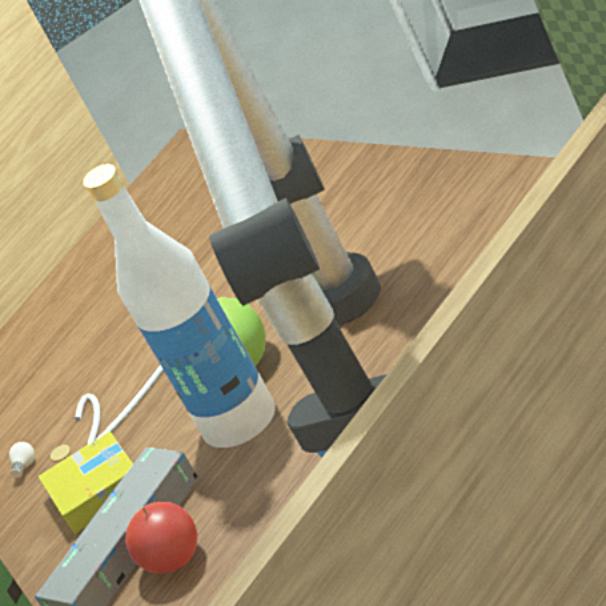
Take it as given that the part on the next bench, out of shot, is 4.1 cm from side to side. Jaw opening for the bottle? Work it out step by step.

Distance from the camera ≈ 210.8 cm
Endpoints: (137, 324), (208, 284)
Span in the image = √((208 − 137)² + (324 − 284)²) = 81 px
Focal length ≈ 2330 px
Actual span = distance from the camera × span in the image / focal length = 210.8 × 81 / 2330 = 7.3 cm
